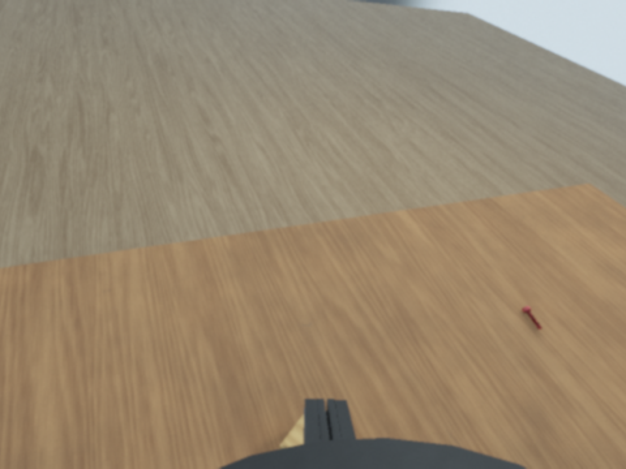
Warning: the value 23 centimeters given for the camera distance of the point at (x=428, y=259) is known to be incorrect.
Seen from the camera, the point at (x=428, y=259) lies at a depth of 31.6 centimeters.
